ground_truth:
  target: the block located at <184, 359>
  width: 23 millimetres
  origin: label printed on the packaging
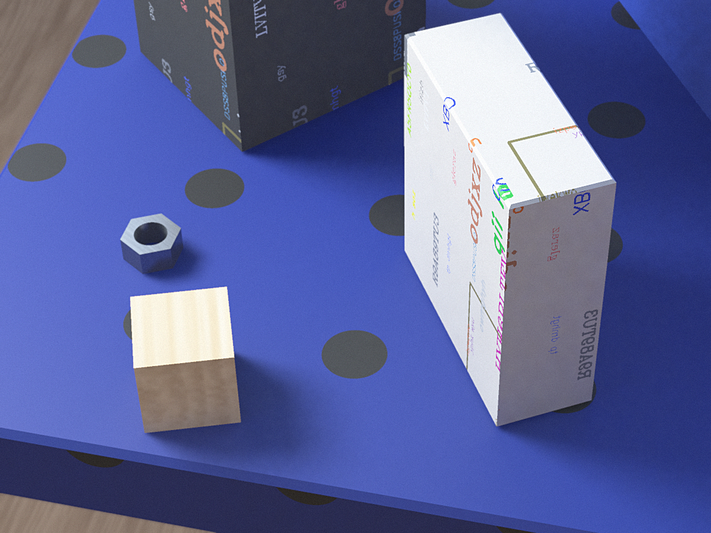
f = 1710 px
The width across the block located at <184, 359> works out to 23 millimetres.
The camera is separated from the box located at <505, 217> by 363 millimetres.
